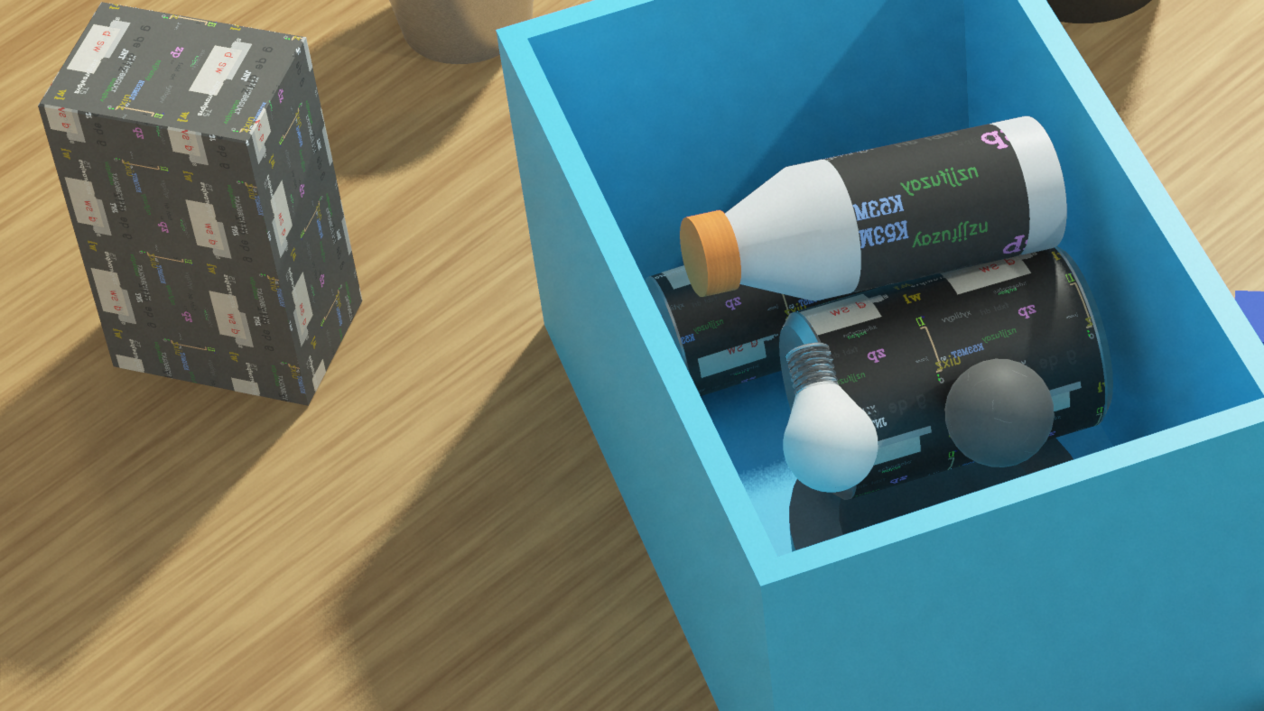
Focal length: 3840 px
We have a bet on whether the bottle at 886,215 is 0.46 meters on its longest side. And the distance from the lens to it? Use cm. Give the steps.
Physical size: about 14.4 cm
Edge pixels: (684, 260), (1062, 176)
Apparent size = sqrt((1062 - 684)^2 + (260 - 176)^2) = 387 px
Depth = focal length * physical size / apparent size = 3840 * 14.4 / 387 = 142.9 cm
